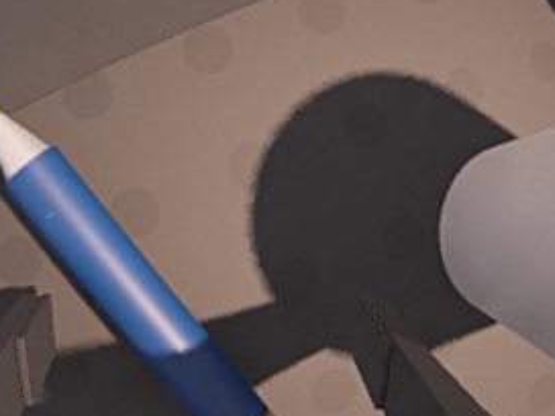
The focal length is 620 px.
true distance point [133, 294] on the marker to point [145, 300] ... 0.003 m
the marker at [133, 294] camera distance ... 0.139 m
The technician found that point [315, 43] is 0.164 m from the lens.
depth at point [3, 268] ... 0.149 m
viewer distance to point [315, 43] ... 0.164 m
